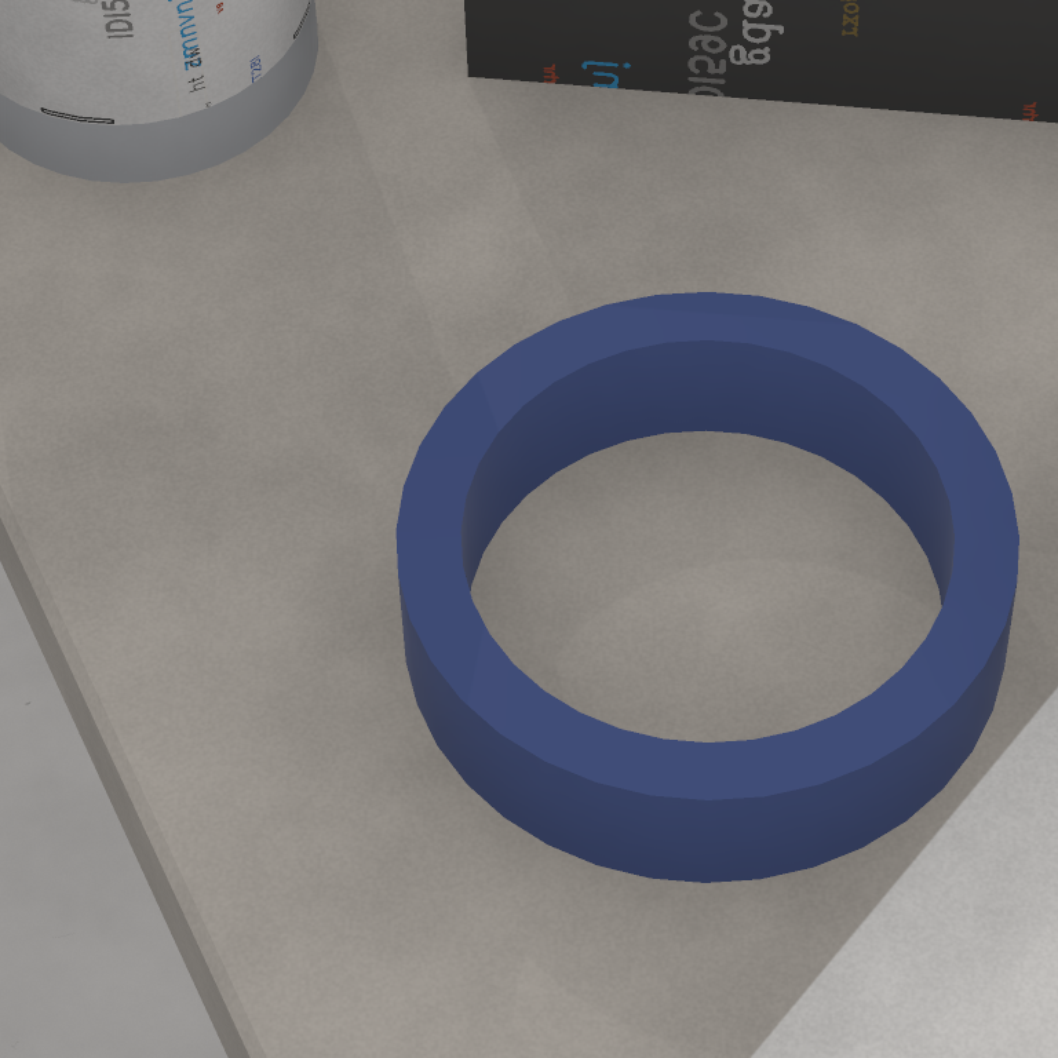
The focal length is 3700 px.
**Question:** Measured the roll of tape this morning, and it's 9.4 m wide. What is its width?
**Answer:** About 9.4 centimeters, going by the photo. Is 9.4 m a typo?

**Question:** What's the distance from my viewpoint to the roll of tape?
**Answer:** about 60.2 centimeters

